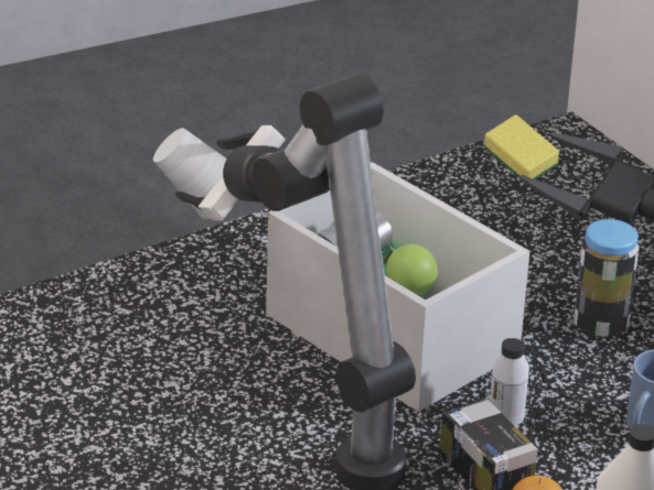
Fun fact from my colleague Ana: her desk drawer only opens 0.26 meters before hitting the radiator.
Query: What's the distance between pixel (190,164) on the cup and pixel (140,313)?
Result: 0.3 meters.
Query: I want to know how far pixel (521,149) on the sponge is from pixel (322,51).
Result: 1.92 meters.
